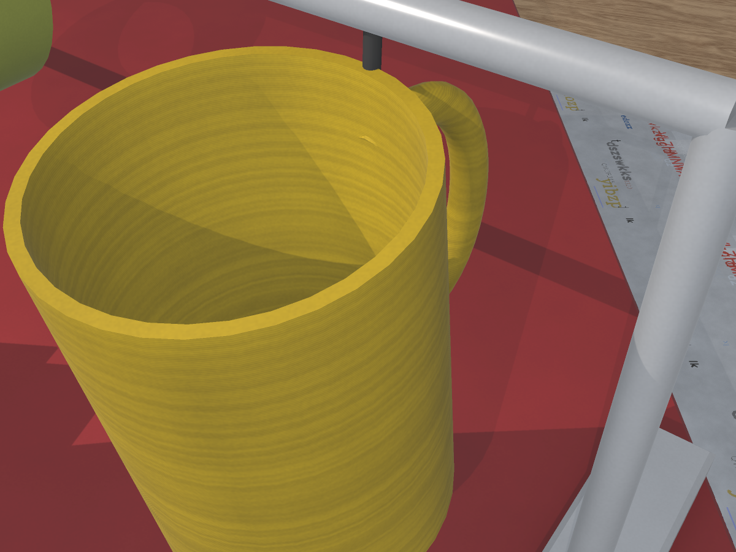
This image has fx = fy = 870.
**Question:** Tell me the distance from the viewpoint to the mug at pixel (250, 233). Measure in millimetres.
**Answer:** about 220mm

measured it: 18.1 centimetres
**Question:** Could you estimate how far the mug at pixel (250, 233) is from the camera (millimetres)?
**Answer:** 181mm

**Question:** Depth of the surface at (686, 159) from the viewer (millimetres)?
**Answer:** about 119mm

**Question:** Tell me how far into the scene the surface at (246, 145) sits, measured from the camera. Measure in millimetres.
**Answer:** about 165mm

